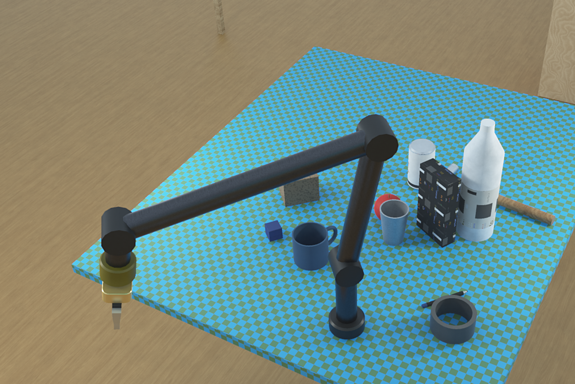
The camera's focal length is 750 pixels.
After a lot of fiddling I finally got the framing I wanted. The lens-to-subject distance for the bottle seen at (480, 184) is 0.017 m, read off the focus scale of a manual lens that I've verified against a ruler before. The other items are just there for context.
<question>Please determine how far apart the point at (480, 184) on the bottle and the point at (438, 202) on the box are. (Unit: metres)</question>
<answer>Roughly 0.1 m.</answer>
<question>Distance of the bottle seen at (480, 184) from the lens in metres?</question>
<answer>That 0.017 m doesn't fit this picture. I'd estimate 1.67 m.</answer>
